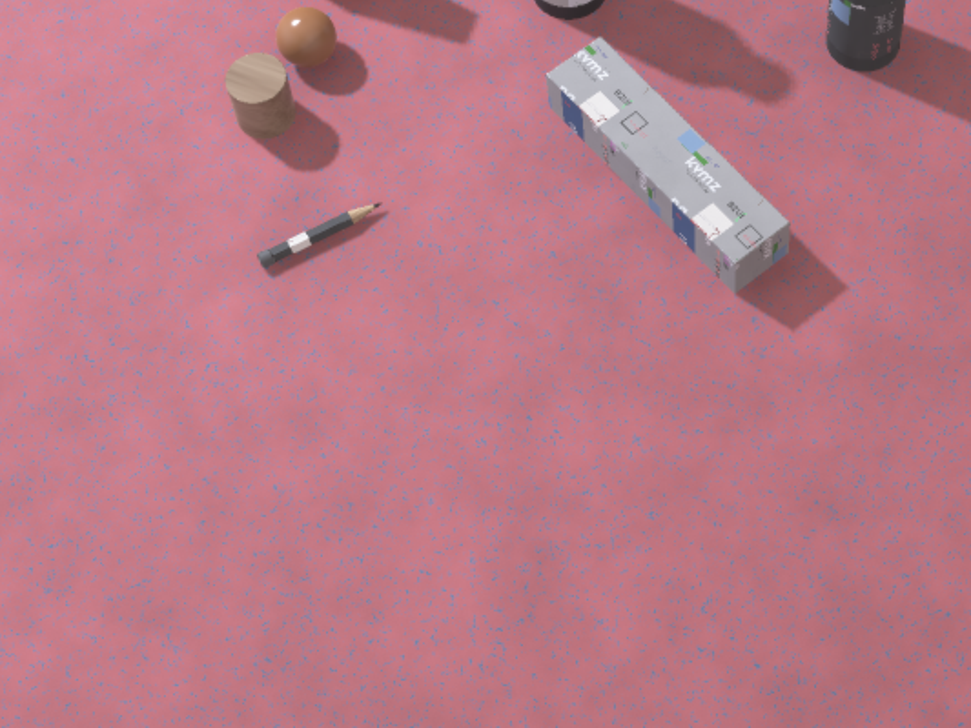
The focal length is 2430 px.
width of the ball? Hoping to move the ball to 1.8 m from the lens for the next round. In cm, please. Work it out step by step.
Distance from the camera ≈ 159.4 cm
Edges: (275, 37), (336, 37)
Apparent size = 336 - 275 = 61 px
Real size = distance from the camera * apparent size / focal length = 159.4 * 61 / 2430 = 4.0 cm
